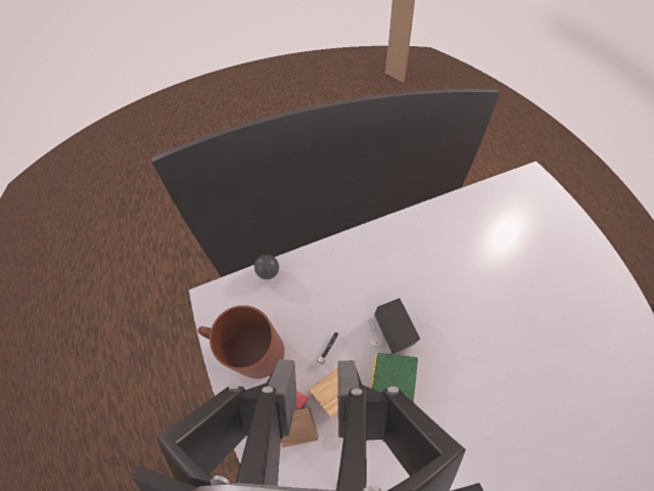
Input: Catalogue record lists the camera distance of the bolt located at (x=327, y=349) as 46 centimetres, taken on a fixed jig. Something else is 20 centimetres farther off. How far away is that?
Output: That comes to 66 centimetres.
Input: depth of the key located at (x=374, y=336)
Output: The camera is 48 centimetres from the key located at (x=374, y=336).
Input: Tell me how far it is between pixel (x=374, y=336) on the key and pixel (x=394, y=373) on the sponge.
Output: Straight line: 8.8 centimetres.
